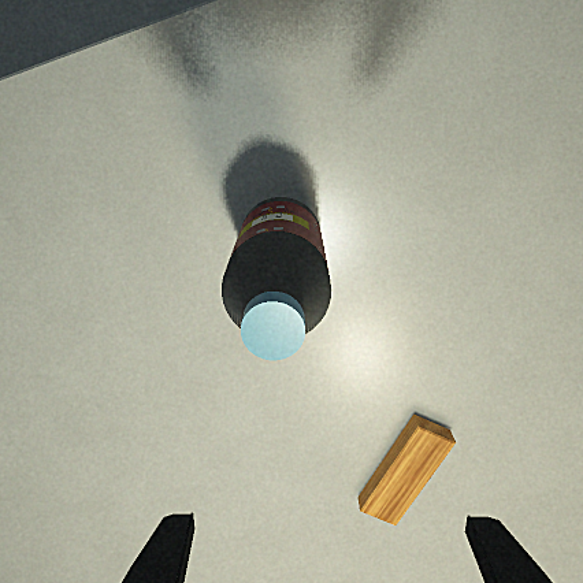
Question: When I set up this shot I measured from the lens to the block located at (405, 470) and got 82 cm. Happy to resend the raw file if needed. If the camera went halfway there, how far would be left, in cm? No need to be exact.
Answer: 41 cm

